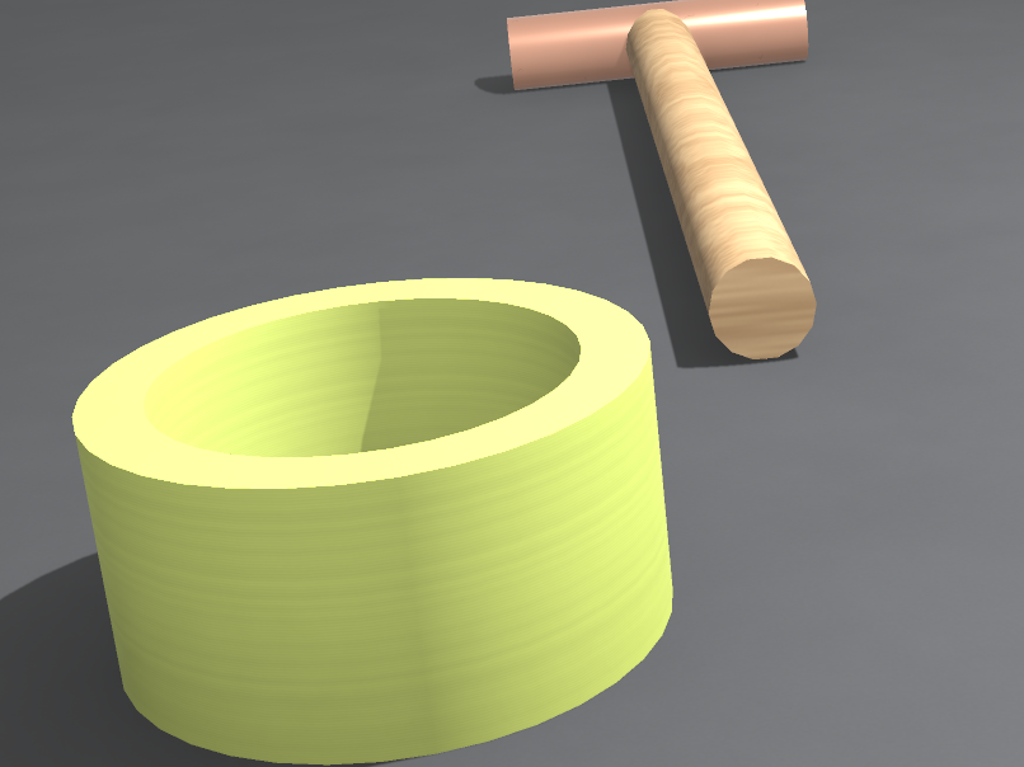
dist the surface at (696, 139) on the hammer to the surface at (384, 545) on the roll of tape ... 28.5 cm
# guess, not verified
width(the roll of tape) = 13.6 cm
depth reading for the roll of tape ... 31.8 cm
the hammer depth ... 58.3 cm
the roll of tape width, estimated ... 9.4 cm
